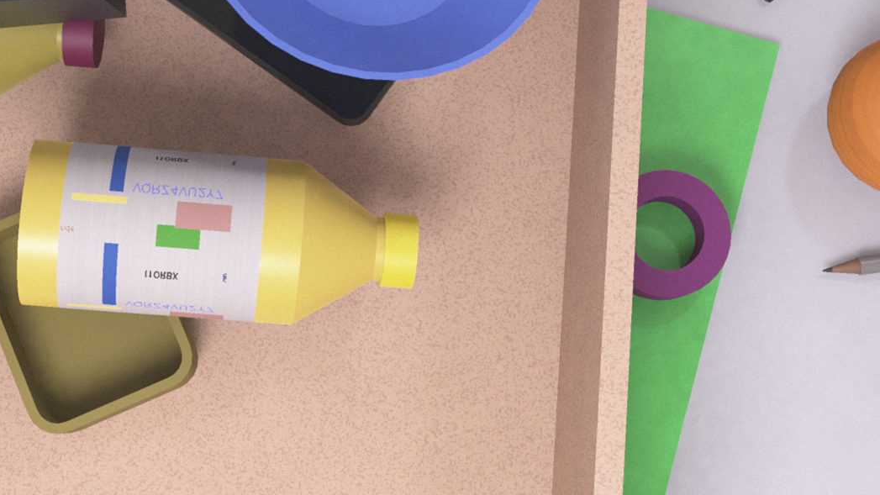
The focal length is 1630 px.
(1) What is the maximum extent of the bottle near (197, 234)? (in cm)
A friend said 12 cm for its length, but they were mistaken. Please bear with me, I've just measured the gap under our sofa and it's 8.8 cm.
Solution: 15.5 cm.
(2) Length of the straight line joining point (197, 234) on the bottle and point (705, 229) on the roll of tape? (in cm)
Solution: 22.3 cm.
